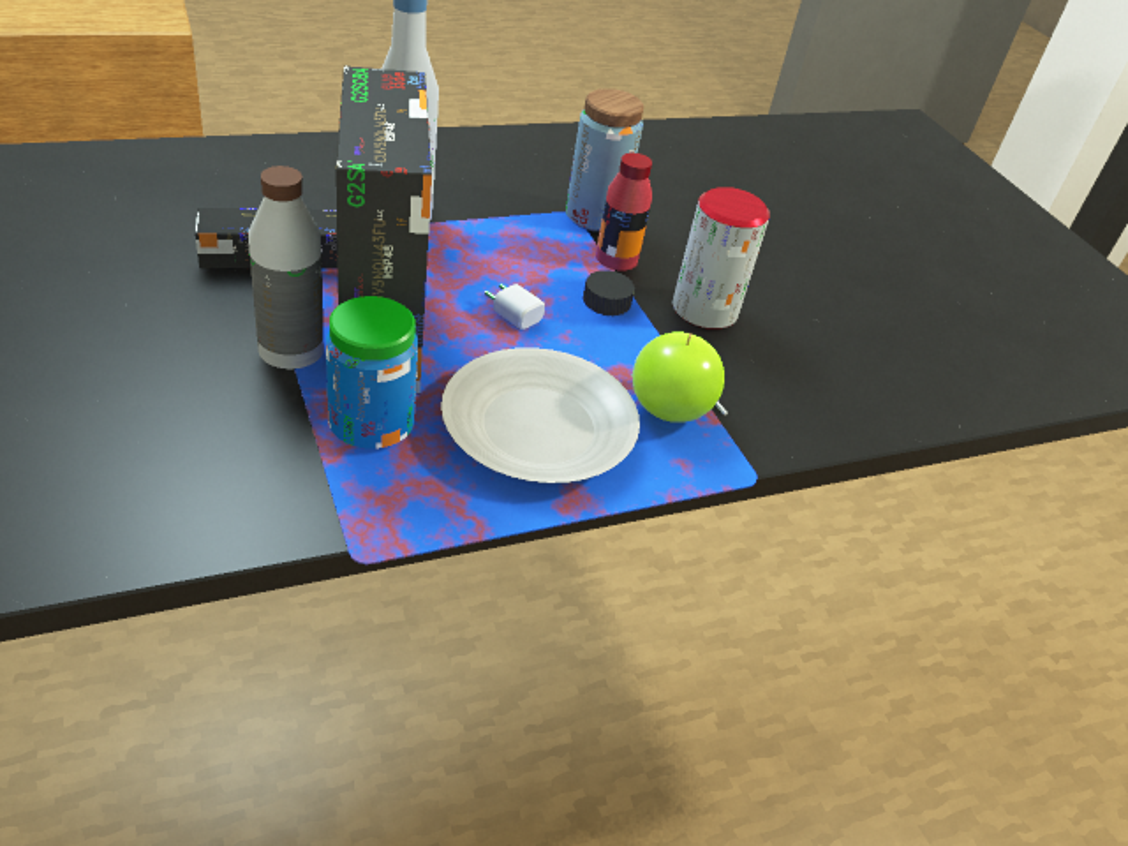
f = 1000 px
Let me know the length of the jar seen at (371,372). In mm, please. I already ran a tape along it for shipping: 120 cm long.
120 cm can't be right. It looks like about 117 millimetres.

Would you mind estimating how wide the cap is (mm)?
Approx. 48 millimetres.

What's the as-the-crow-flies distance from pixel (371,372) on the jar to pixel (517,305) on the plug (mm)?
Approx. 222 millimetres.

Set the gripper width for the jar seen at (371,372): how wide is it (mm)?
Approx. 65 millimetres.

